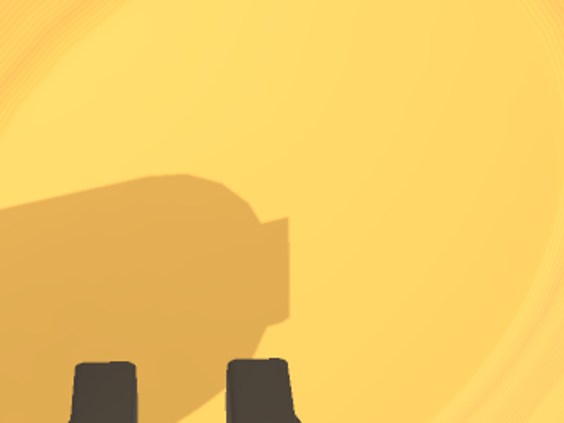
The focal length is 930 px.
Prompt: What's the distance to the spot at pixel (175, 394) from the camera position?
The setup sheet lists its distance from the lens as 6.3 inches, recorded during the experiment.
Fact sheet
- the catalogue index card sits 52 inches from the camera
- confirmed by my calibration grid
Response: 6.3 inches

